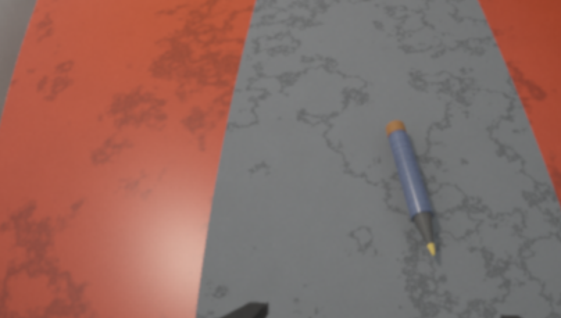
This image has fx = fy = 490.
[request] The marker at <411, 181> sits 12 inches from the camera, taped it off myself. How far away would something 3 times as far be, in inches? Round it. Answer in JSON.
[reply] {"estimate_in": 36}
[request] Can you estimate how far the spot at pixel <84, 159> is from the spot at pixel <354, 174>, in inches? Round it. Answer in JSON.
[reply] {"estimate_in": 9}
